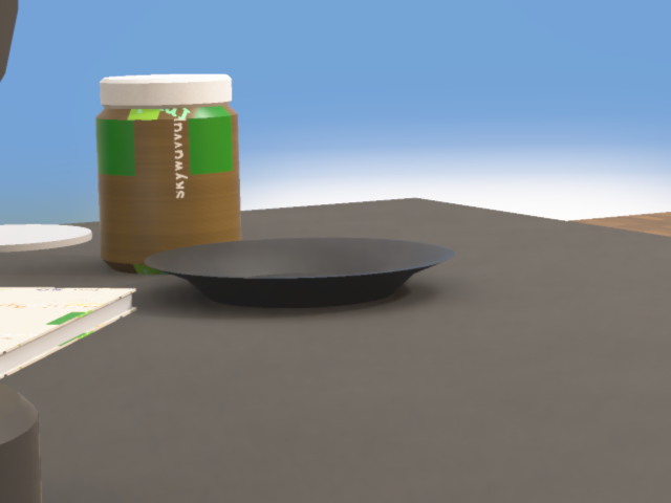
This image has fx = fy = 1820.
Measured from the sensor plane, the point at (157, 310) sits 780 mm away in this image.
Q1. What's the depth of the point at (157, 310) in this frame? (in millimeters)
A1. 780 mm

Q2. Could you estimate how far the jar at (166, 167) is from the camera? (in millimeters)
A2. 878 mm

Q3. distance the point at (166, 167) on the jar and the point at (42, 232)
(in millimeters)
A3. 194 mm

